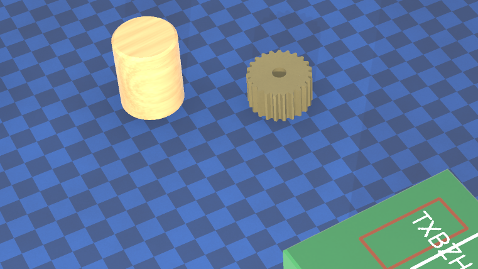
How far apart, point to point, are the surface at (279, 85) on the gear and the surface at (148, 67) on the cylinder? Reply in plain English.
It comes to 2.8 inches.
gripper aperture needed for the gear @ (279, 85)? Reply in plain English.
Something like 1.4 inches.
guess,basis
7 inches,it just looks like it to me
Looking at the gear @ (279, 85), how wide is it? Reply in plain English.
Maybe 1.4 inches.
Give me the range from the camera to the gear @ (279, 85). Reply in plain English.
It's 27.7 inches away.
